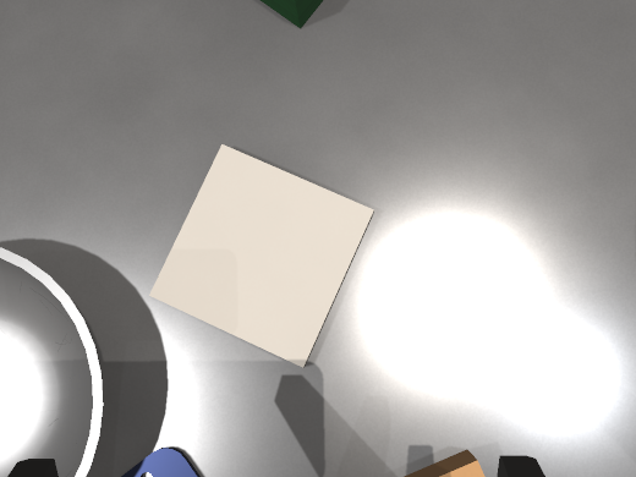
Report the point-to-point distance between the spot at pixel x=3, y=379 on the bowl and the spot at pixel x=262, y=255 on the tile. Approx. 3.7 inches
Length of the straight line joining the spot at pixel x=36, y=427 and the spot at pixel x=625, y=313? Approx. 7.6 inches
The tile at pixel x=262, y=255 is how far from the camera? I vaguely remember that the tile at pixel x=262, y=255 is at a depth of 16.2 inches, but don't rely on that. Approx. 9.1 inches
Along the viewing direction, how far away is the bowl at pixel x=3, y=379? Approx. 9.2 inches
